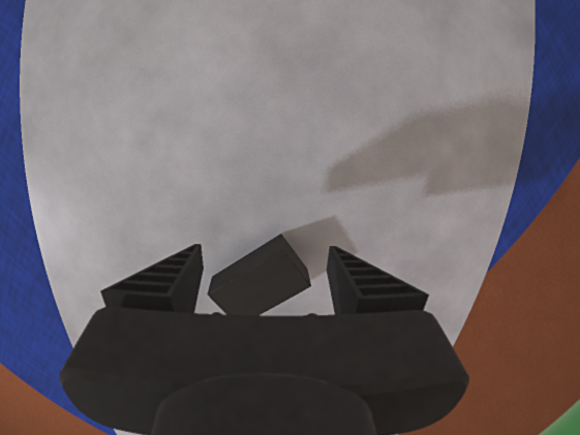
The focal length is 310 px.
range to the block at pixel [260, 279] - 8 inches.
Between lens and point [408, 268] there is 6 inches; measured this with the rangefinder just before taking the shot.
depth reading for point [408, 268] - 6 inches.
